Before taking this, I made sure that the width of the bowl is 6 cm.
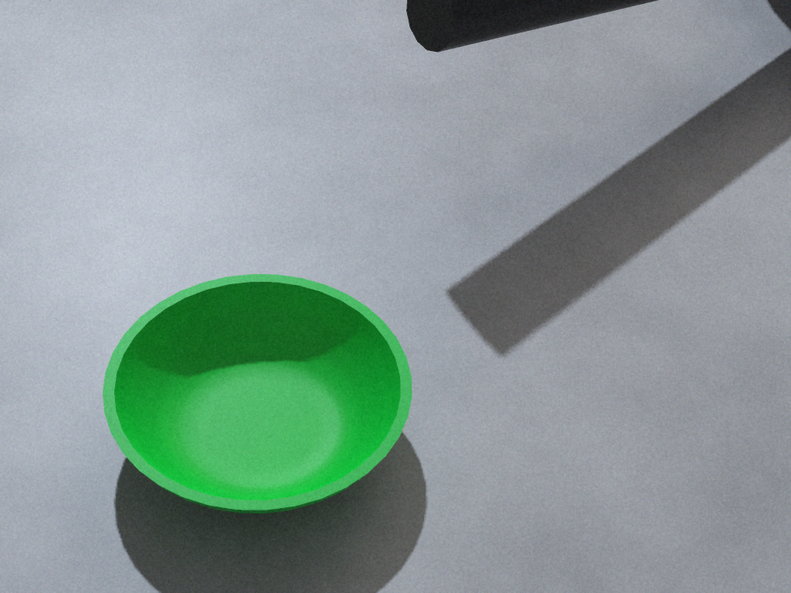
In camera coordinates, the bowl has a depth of 33 cm.
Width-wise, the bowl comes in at 6 cm.
